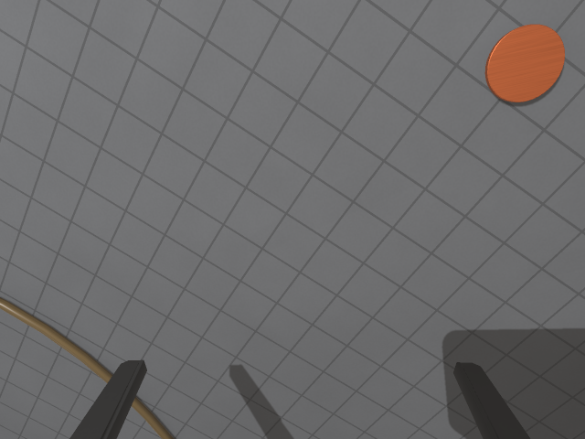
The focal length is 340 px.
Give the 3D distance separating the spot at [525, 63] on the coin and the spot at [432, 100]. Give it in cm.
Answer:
2.7
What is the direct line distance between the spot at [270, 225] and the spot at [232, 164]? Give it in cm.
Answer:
2.7
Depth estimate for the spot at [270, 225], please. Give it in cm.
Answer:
13
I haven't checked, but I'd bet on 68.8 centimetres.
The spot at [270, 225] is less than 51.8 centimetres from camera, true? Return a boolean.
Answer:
True
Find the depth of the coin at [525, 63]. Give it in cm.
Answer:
10.1
